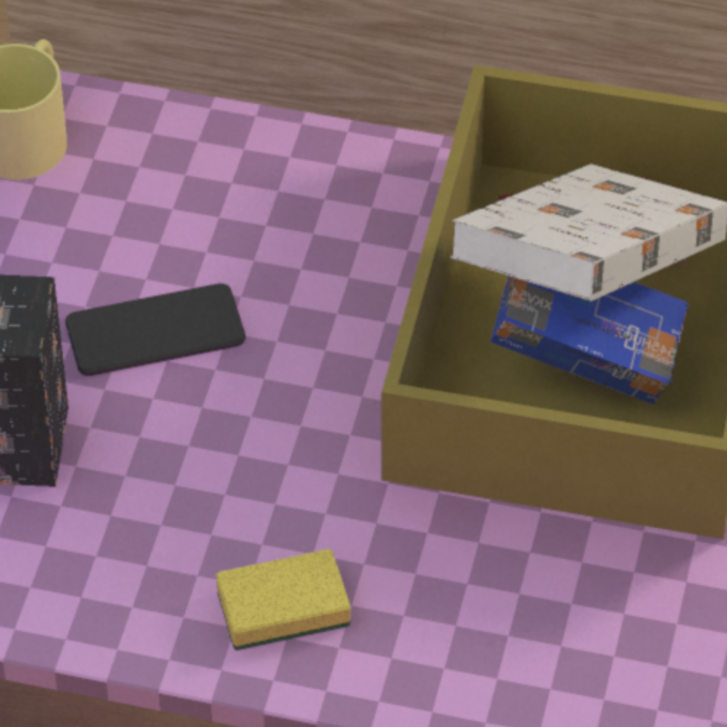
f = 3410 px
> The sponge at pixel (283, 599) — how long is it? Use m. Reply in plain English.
Along its longest axis, the sponge at pixel (283, 599) measures 0.1 m.
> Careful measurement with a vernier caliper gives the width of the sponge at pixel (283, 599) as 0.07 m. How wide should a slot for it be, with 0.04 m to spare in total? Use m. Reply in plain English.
That would be 0.11 m.
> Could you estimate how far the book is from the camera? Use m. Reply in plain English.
The range from the camera to the book is 2.94 m.
